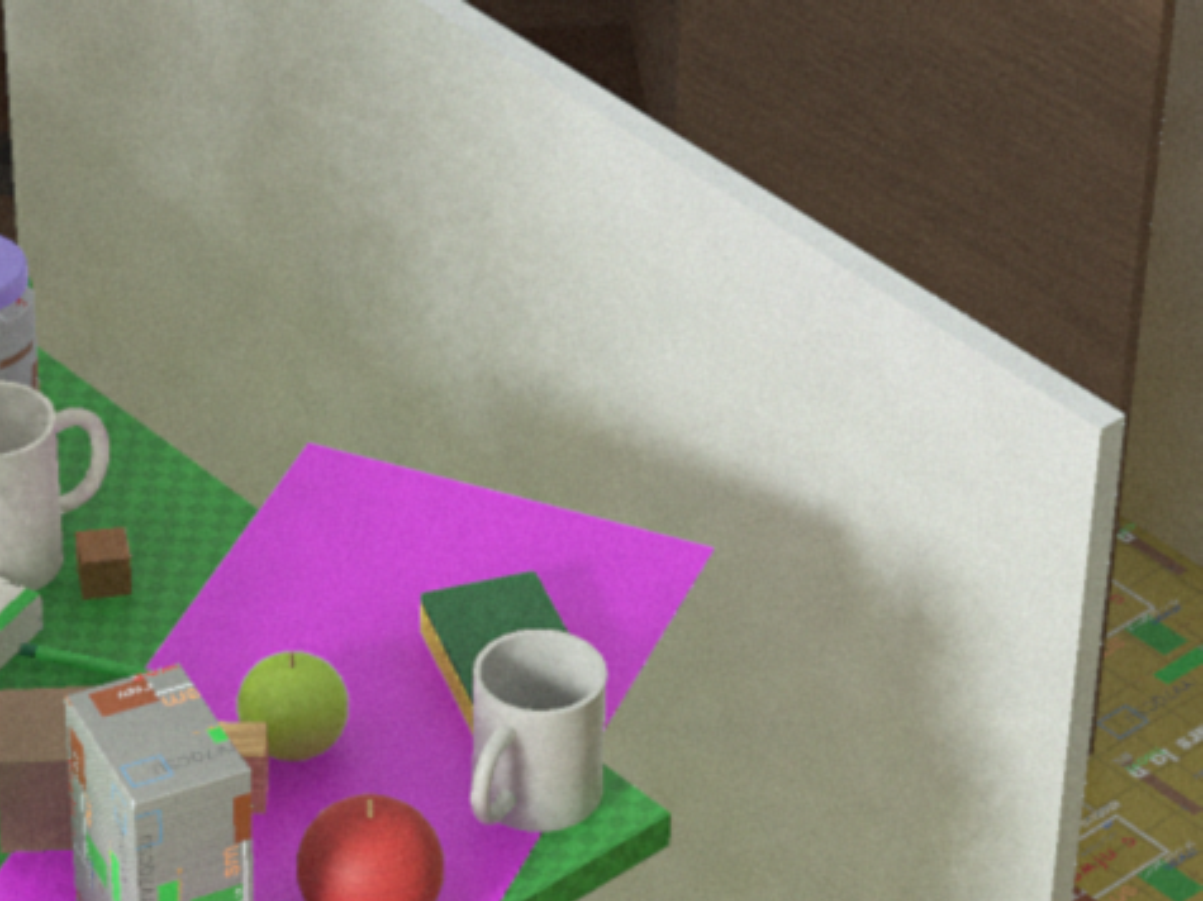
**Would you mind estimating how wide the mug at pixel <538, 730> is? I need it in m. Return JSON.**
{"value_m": 0.07}

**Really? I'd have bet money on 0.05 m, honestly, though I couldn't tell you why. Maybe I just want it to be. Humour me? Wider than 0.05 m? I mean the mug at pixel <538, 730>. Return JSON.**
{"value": true}

